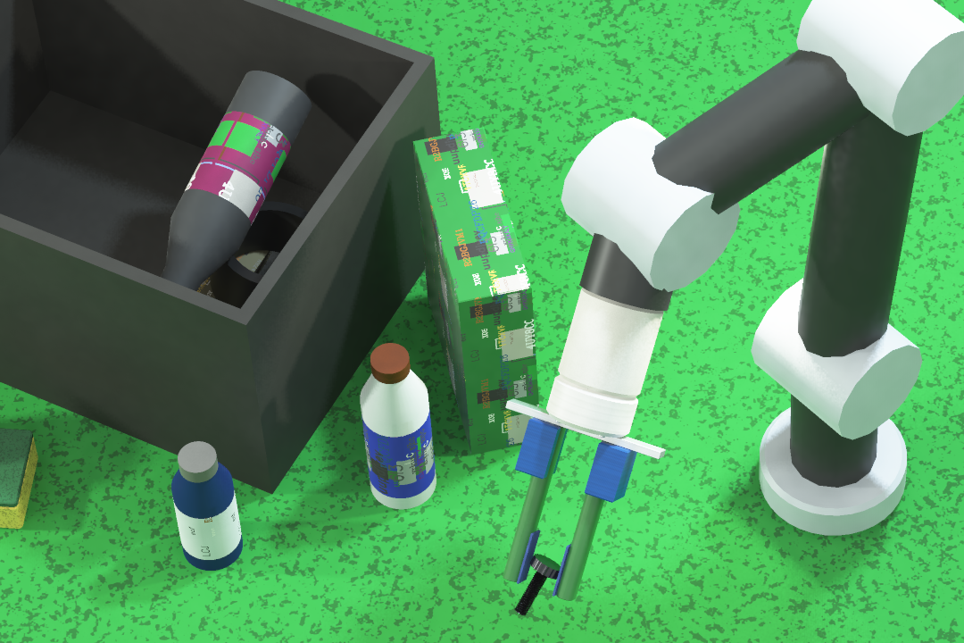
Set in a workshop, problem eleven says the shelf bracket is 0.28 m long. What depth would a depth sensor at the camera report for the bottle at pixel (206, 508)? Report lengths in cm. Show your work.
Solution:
True size ≈ 4.8 cm
Opposite edges: (175, 511), (236, 500)
Size in pixels = sqrt((236 - 175)^2 + (511 - 500)^2) = 62 px
Focal length ≈ 3990 px
Distance from the camera = focal length * true size / size in pixels = 3990 * 4.8 / 62 = 308.9 cm
